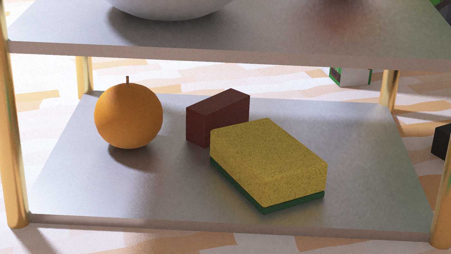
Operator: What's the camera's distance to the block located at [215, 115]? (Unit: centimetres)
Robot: 62
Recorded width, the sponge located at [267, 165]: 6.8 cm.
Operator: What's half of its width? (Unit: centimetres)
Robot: 3.4
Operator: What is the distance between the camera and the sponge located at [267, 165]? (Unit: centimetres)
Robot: 53.2
